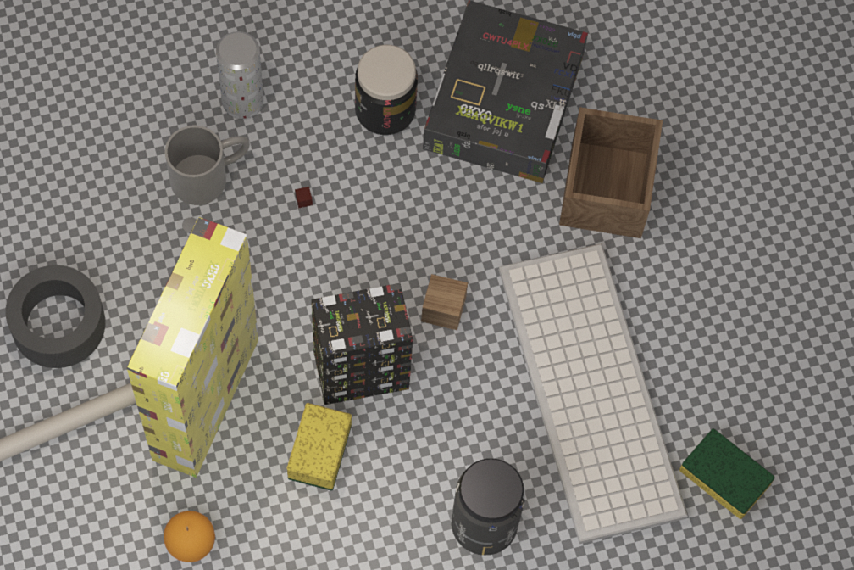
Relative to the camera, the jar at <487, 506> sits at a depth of 233 centimeters.
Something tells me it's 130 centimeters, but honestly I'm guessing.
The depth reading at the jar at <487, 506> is 233 centimeters.
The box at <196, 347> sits 223 centimeters from the camera.
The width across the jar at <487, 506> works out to 8 centimeters.
